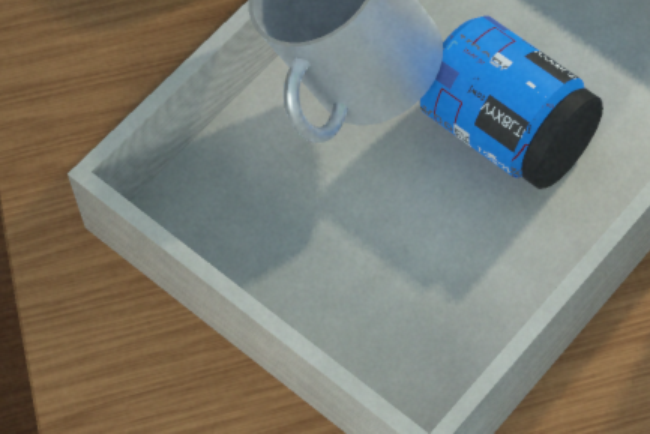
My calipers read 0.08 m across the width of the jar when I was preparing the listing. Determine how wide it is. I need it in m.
0.08 m
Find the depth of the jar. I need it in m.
1.54 m
